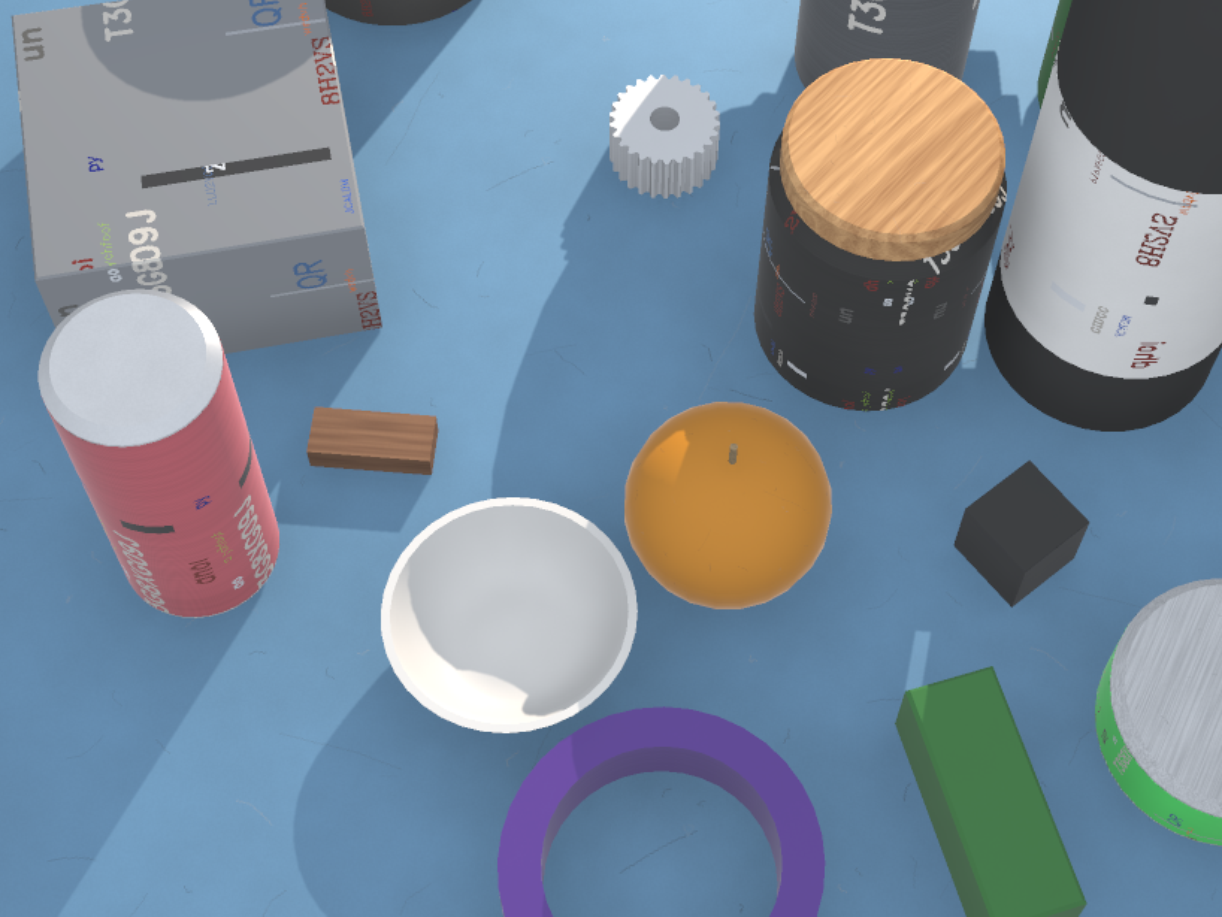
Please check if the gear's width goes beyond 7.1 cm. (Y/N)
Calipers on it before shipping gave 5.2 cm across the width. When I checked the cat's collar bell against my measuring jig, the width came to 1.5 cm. N
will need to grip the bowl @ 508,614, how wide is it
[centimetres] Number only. 10.8
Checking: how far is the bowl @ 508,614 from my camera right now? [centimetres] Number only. 95.3
